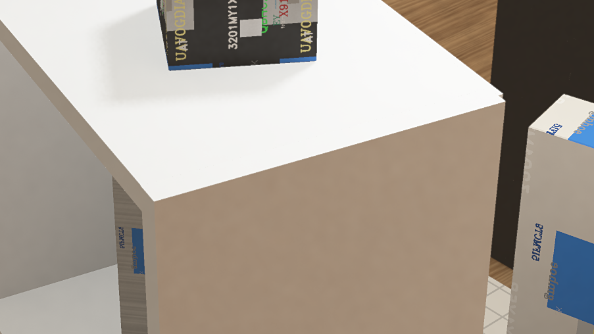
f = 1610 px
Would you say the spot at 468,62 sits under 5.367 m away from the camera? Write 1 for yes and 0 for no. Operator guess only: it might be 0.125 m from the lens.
1

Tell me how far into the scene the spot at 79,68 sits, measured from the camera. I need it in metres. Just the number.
0.788

